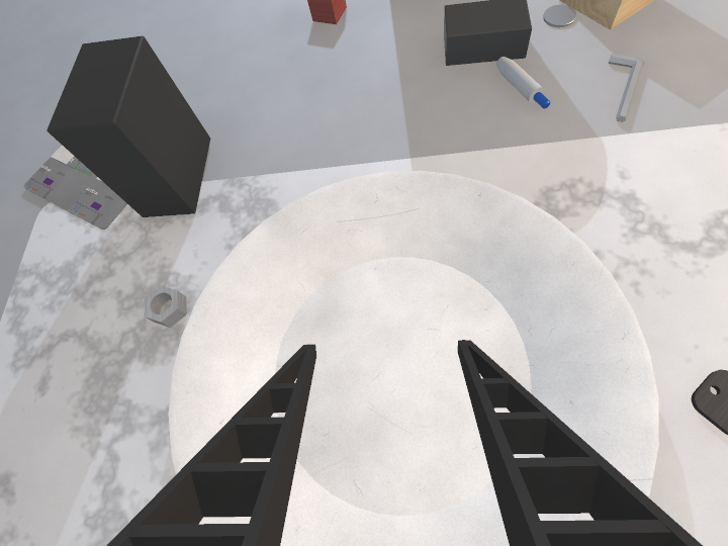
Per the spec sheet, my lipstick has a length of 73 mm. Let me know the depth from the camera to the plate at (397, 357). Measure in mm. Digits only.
217
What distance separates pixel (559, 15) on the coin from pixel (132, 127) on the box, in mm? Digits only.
288
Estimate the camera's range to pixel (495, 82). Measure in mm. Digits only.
293
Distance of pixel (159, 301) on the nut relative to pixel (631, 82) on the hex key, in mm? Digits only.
312
